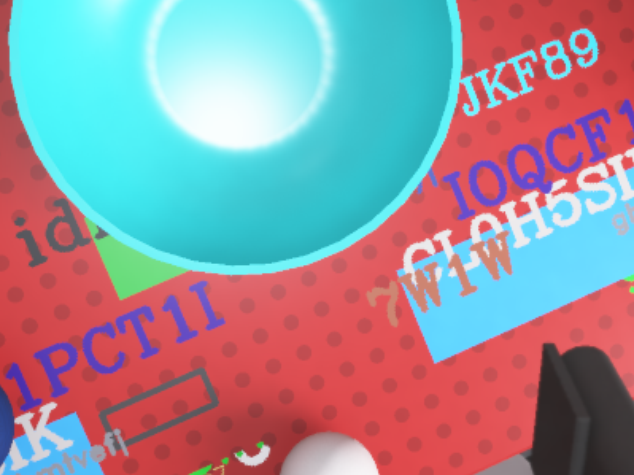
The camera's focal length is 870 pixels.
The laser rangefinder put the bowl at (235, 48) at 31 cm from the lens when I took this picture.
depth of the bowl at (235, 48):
31 cm.
